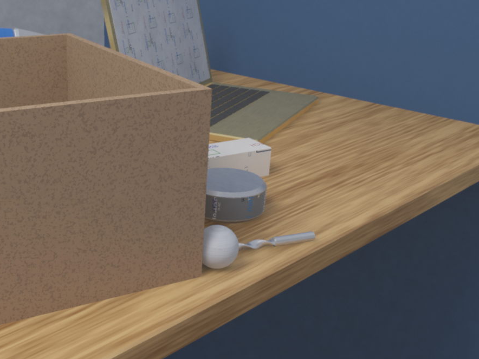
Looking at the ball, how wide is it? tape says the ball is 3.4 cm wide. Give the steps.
Physical size = 3.4 cm, as given
So the width is 3.4 cm.
